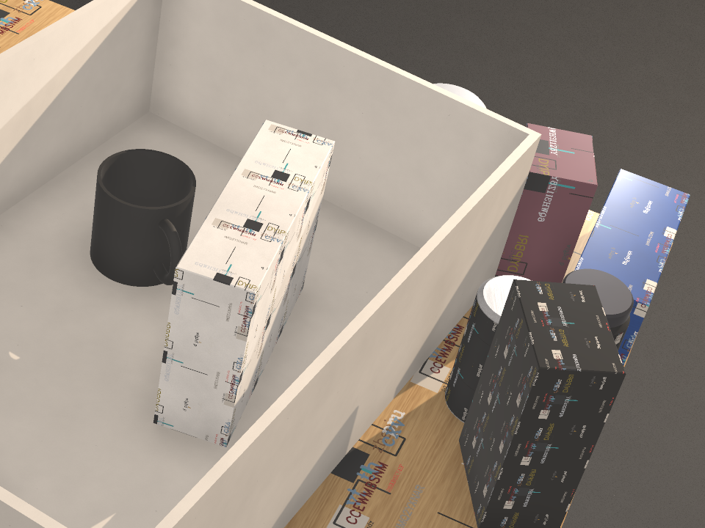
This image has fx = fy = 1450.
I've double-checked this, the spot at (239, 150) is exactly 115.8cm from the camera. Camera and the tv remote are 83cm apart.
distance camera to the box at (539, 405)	83.9cm
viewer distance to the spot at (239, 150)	115.8cm
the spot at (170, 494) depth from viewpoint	88.2cm
